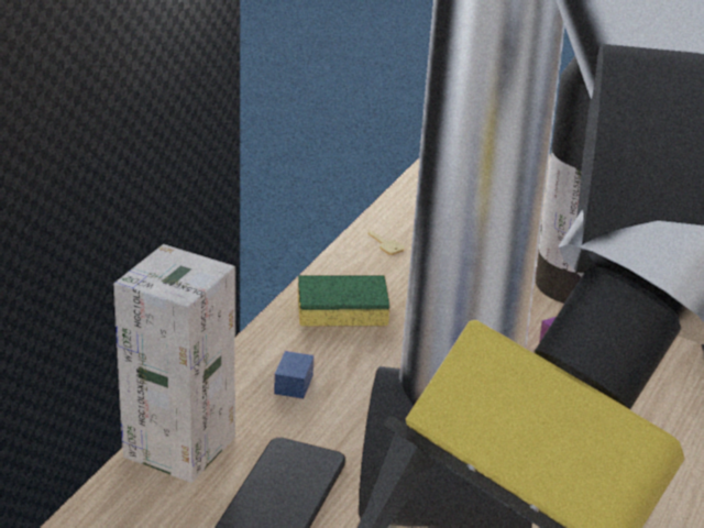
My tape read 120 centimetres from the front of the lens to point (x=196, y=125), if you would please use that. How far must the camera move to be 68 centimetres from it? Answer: That would be 52 centimetres.
